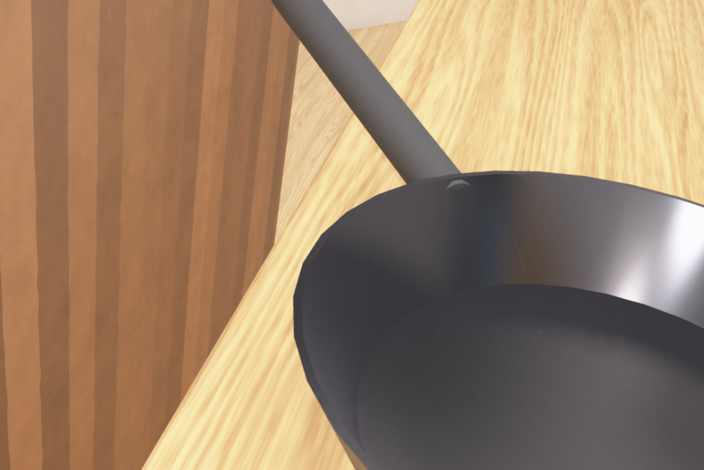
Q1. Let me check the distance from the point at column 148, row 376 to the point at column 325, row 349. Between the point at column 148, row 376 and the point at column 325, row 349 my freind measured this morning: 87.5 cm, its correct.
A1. The straight-line distance between the point at column 148, row 376 and the point at column 325, row 349 is 87.5 cm.

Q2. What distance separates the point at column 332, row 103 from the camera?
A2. Relative to the camera, the point at column 332, row 103 sits at a depth of 239 cm.

